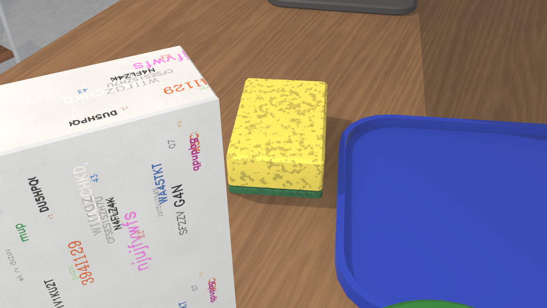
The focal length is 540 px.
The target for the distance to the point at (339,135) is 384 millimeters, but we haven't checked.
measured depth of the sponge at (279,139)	364 millimeters.
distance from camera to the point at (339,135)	422 millimeters.
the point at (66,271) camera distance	187 millimeters.
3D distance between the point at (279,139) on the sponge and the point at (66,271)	199 millimeters.
